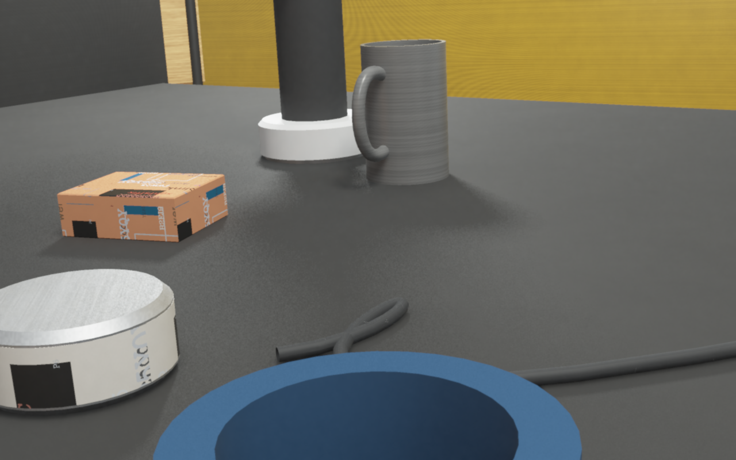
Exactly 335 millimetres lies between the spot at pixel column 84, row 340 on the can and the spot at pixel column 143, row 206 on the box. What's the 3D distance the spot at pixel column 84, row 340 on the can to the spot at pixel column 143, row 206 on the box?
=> 335 millimetres
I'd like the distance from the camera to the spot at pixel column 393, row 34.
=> Approx. 5007 millimetres
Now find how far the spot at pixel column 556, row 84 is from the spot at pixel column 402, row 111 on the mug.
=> Approx. 3876 millimetres
